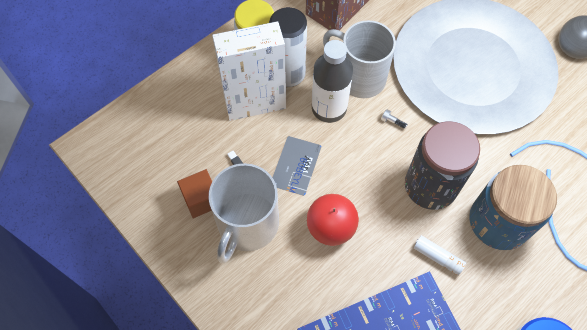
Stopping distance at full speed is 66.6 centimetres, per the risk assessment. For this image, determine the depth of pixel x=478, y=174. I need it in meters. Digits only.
0.9
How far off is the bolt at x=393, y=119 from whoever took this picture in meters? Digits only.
0.923
